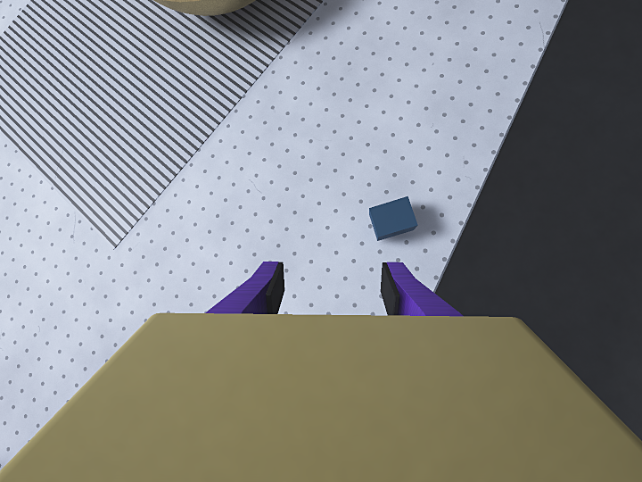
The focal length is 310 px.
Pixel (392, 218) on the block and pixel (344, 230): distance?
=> Roughly 4.9 cm in a straight line.
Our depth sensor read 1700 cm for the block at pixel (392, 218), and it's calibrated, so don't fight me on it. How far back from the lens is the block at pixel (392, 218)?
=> That 1700 cm doesn't fit this picture. I'd estimate 25.3 cm.
